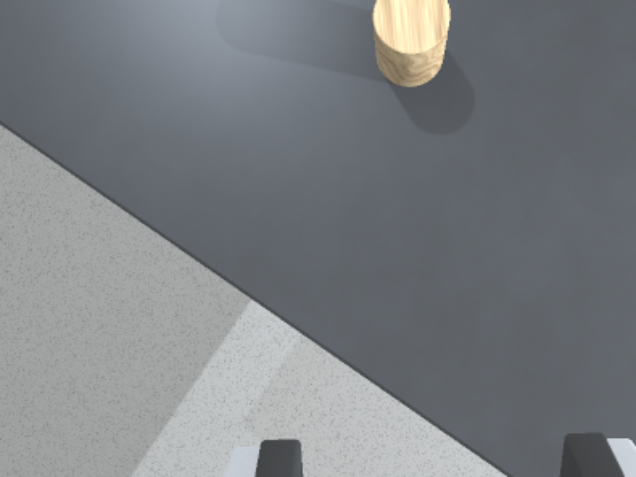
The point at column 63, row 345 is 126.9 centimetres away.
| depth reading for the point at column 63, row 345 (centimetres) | 126.9 |
